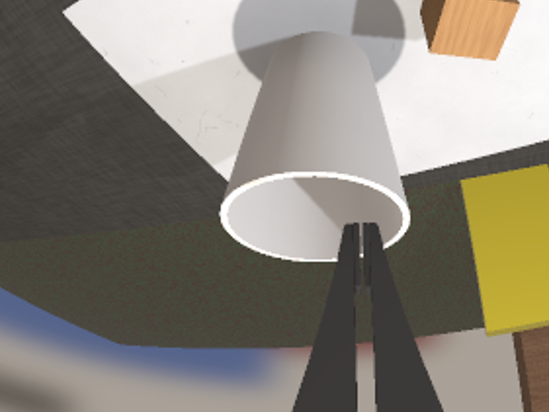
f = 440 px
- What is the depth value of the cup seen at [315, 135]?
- 16.9 centimetres
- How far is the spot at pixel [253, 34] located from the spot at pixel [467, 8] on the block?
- 11.4 centimetres
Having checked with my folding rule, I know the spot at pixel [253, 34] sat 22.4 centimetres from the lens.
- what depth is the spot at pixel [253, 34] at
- 22.4 centimetres
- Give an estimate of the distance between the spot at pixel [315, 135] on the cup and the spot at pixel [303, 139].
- 0.5 centimetres
